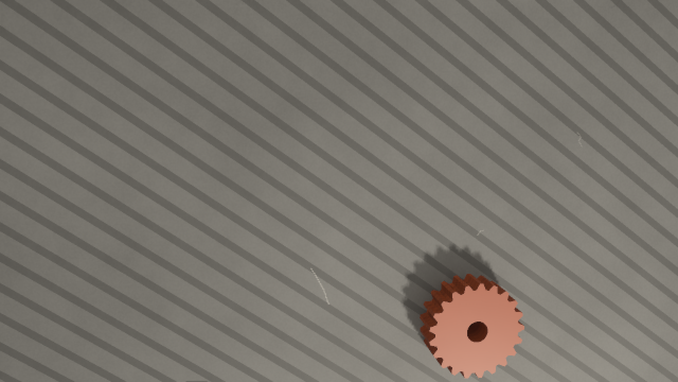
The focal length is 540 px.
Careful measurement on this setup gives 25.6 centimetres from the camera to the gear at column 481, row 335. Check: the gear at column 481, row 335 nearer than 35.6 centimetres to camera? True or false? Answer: true
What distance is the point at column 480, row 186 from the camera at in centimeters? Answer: approx. 25.7 centimetres
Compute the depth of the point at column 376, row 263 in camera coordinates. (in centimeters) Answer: approx. 25.5 centimetres
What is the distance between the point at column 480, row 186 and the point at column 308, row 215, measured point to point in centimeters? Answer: approx. 8.3 centimetres
